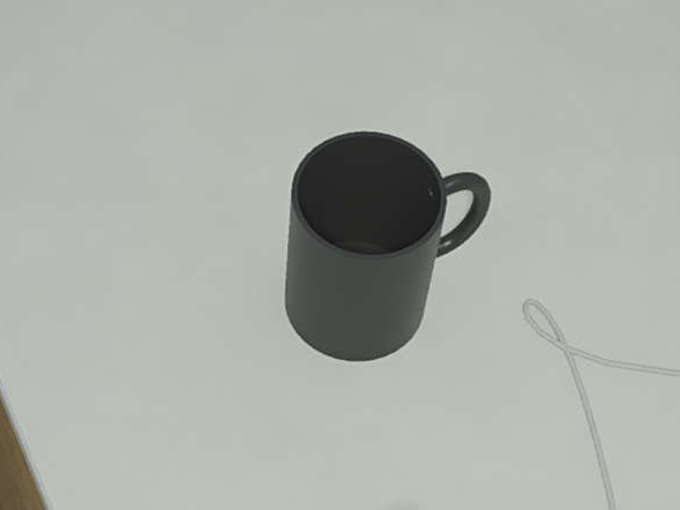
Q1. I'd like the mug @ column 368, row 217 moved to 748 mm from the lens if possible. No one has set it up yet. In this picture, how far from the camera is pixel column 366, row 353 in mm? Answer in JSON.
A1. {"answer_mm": 861}

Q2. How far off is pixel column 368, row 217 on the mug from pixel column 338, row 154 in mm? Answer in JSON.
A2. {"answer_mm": 66}

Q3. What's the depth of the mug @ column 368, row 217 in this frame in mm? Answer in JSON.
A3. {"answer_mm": 883}

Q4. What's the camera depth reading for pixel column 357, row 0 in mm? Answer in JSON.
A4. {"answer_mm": 1007}

